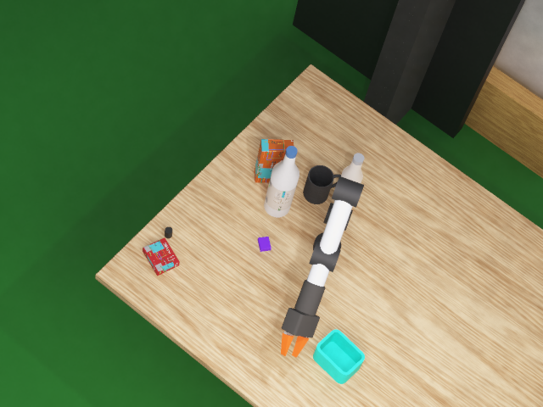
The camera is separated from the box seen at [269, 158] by 3.21 meters.
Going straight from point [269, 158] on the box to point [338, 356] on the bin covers 0.59 meters.
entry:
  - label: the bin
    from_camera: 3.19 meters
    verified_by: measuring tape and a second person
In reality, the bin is 0.13 meters wide.
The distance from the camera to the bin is 3.19 meters.
